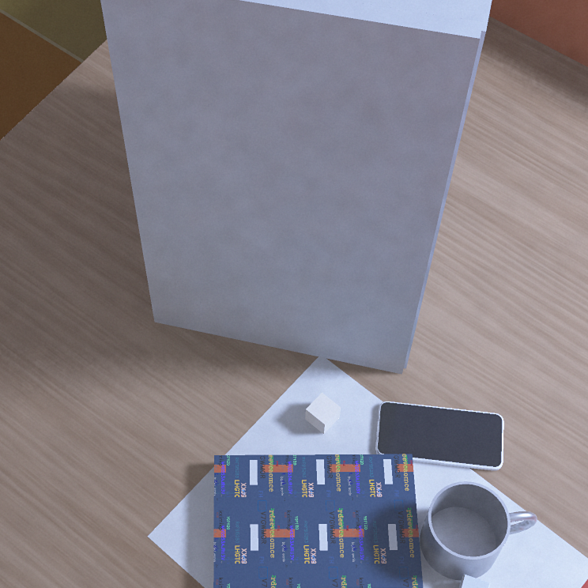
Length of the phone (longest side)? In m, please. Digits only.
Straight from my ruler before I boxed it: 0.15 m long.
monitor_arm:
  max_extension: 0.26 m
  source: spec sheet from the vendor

0.15

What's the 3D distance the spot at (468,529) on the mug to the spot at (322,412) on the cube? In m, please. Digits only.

0.22

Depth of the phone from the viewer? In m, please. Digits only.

1.45

